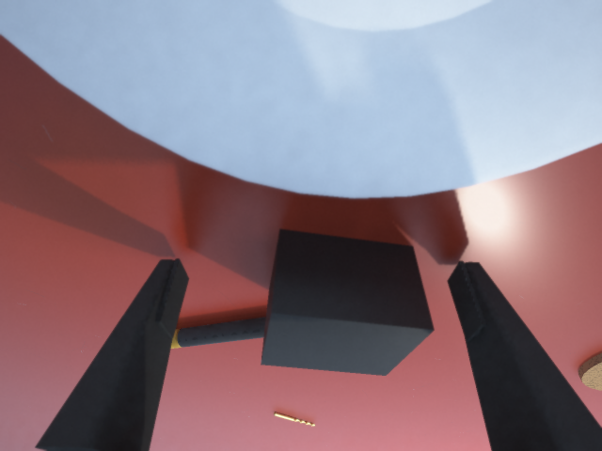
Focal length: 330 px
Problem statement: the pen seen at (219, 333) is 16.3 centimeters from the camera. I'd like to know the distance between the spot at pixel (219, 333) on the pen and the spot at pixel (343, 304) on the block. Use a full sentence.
As the crow flies, the spot at pixel (219, 333) on the pen to the spot at pixel (343, 304) on the block is 8.8 centimeters.
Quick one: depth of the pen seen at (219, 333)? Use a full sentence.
The distance between the lens and the pen seen at (219, 333) is 16.3 centimeters.
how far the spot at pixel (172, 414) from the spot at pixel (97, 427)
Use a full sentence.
The direct distance between the spot at pixel (172, 414) and the spot at pixel (97, 427) works out to 29 centimeters.
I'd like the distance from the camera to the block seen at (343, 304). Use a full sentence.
The depth at the block seen at (343, 304) is 9.9 centimeters.
